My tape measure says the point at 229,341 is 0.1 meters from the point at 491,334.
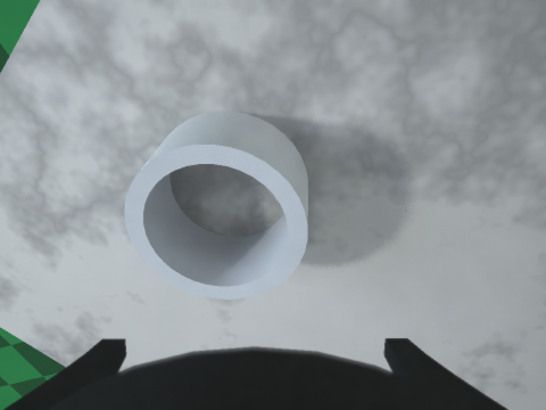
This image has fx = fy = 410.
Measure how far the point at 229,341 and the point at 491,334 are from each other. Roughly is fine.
Measured point to point, the point at 229,341 and the point at 491,334 are 0.1 meters apart.
